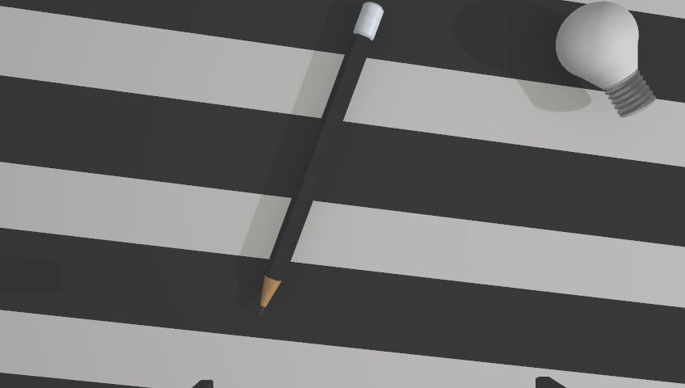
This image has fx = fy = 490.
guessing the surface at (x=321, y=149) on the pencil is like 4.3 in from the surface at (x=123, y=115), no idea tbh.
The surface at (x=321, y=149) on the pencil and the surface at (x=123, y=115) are 3.2 in apart.
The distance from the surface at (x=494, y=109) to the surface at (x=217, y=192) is 4.7 in.
